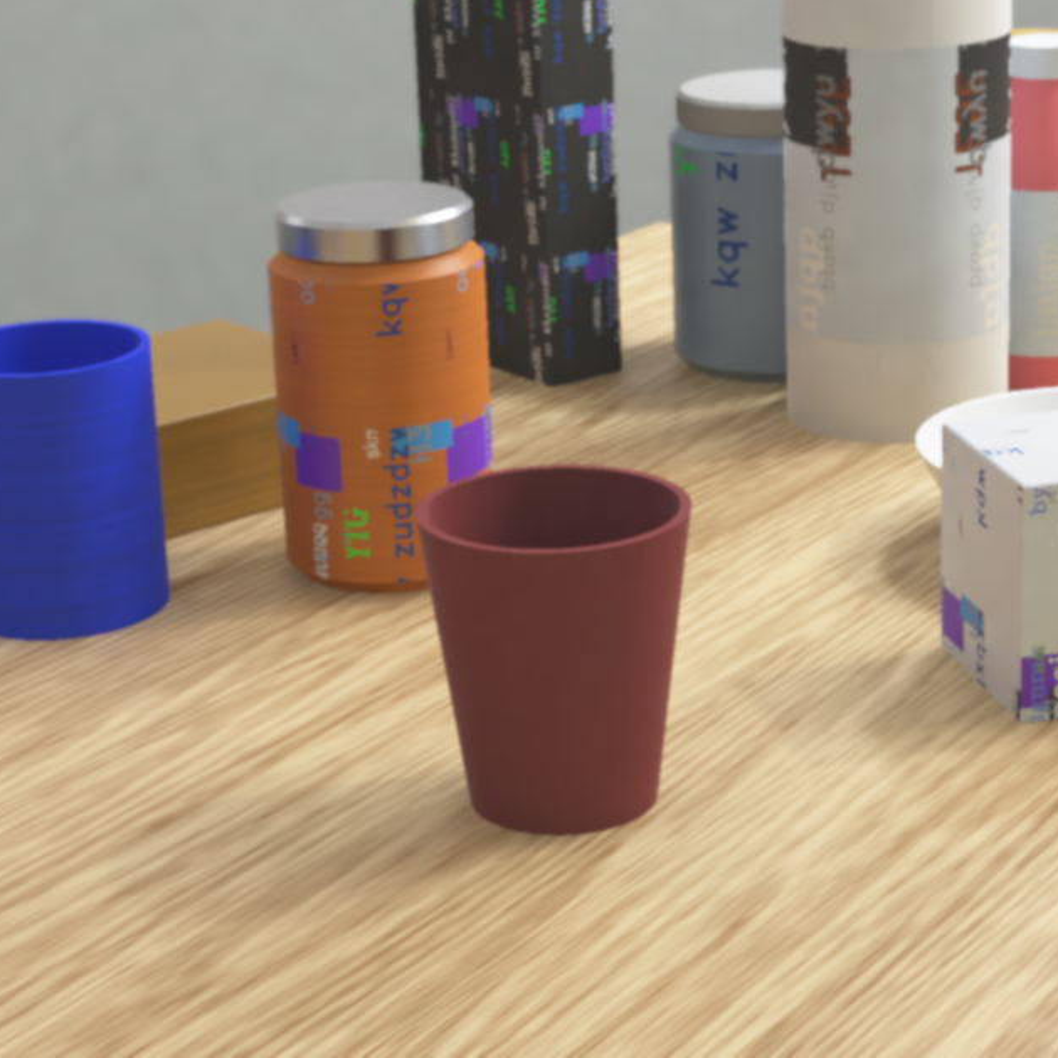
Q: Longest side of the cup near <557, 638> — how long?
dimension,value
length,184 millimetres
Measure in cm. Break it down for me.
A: Physical size: about 18.4 cm (given)
So the length is 18.4 cm.
